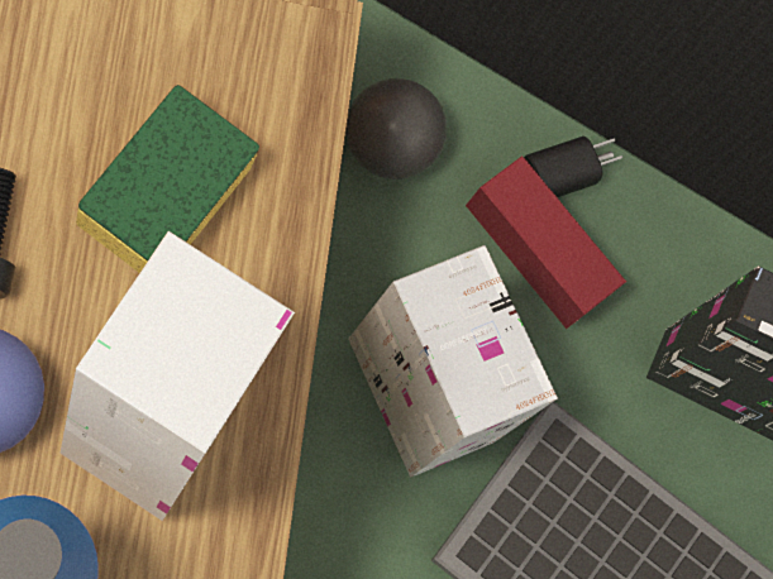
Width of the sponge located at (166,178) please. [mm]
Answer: 60mm.
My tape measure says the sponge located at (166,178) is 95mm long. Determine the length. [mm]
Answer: 95mm.
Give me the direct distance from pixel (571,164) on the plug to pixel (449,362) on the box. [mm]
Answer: 236mm.
